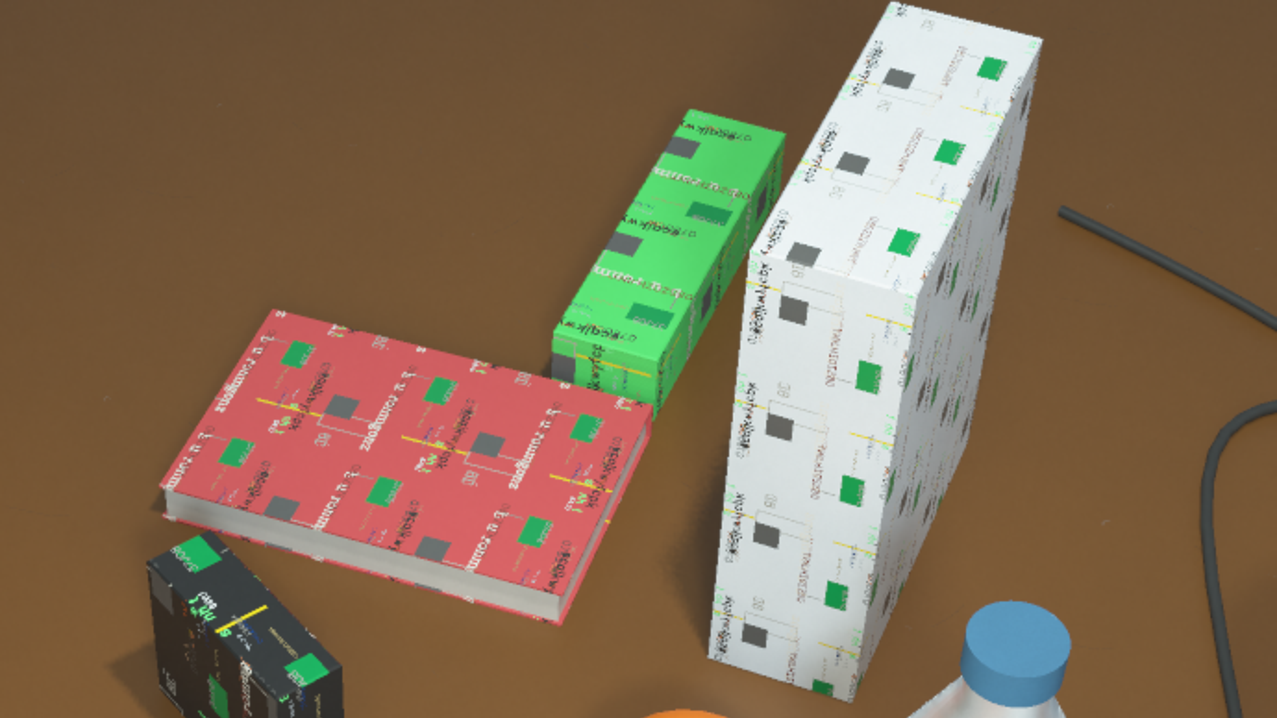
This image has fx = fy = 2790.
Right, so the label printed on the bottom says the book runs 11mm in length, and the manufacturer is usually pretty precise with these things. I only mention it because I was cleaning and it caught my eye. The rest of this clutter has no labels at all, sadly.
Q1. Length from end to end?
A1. I think there's been a mix-up: it looks like 173mm, not 11mm.

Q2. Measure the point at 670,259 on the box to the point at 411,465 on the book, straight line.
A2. I'd say 157mm.

